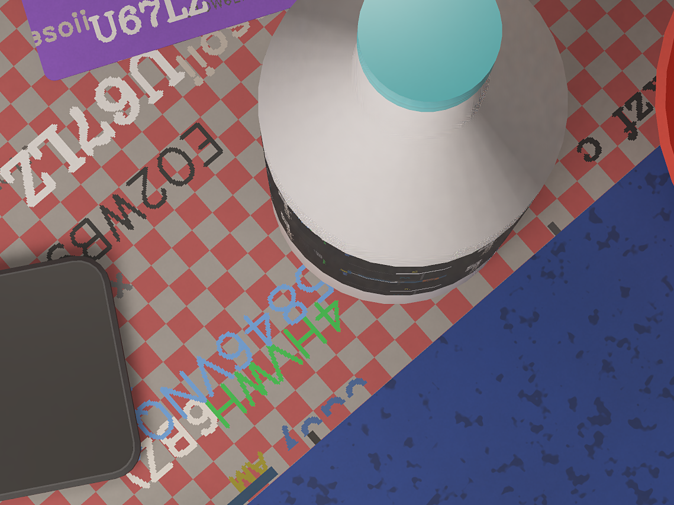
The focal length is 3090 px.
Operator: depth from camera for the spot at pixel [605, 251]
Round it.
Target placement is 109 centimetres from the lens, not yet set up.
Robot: 94 centimetres
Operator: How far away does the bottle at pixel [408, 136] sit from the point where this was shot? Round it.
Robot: 70 centimetres
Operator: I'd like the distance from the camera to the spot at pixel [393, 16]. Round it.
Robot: 64 centimetres
